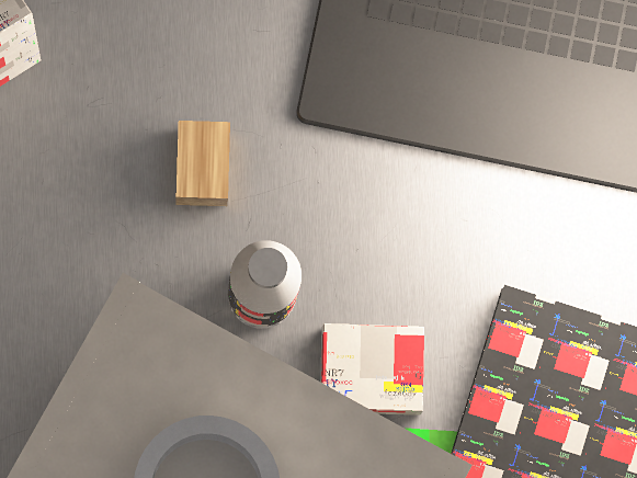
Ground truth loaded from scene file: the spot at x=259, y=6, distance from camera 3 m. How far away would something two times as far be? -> 6 m
